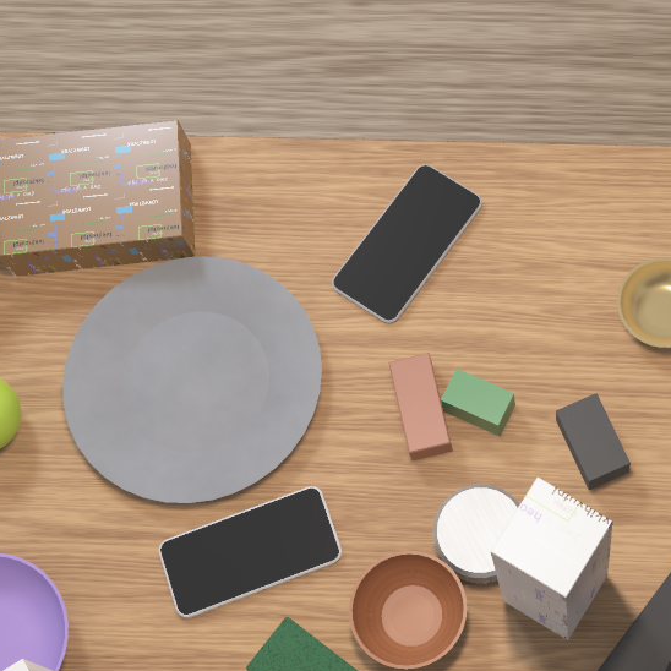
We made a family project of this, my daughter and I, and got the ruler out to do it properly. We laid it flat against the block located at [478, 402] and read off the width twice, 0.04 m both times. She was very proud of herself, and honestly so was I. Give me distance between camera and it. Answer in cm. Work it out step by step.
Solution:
True span = 4.0 cm (given)
Endpoints: (469, 422), (487, 381)
Span in pixels = √((487 − 469)² + (422 − 381)²) = 45 px
Focal length ≈ 1530 px
Depth = focal length × true span / span in pixels = 1530 × 4.0 / 45 = 136.0 cm
